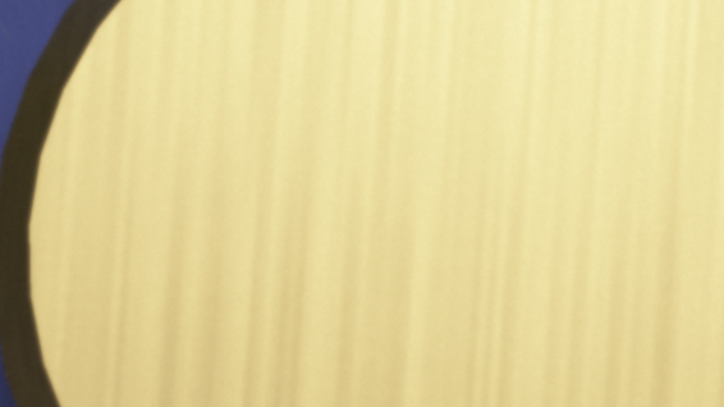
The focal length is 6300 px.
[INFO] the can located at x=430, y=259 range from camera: 0.603 metres
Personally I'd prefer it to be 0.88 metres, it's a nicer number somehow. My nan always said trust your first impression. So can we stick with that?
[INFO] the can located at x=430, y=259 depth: 0.603 metres
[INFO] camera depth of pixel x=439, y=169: 0.603 metres
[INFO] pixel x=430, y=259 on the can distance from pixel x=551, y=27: 0.025 metres
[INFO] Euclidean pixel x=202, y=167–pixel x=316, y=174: 0.011 metres
